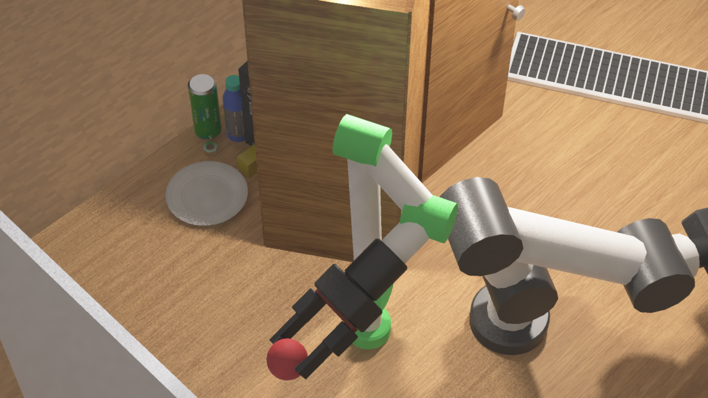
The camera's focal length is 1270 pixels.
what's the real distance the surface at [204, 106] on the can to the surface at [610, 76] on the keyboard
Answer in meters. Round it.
0.8
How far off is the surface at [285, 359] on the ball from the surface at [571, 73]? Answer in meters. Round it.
1.1
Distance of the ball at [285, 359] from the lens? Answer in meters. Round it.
1.7
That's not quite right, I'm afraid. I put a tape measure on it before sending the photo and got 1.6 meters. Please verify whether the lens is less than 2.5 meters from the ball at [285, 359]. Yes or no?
Yes.
